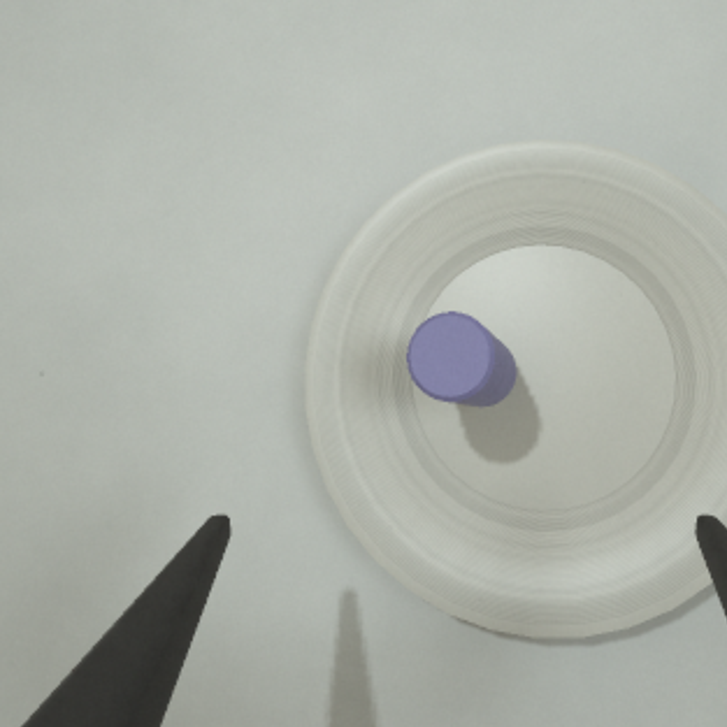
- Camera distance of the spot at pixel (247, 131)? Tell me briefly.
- It's about 27.3 cm away.
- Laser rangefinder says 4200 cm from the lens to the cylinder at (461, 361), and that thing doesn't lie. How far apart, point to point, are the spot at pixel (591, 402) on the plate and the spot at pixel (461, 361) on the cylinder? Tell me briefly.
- Around 6.5 cm.
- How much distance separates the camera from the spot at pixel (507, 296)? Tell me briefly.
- Depth: 23.4 cm.
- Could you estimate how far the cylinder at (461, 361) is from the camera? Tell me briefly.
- About 18.1 cm, going by the photo. Is 4200 cm a typo?
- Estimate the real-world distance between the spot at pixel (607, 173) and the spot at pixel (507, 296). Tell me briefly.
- I get 5.1 cm.
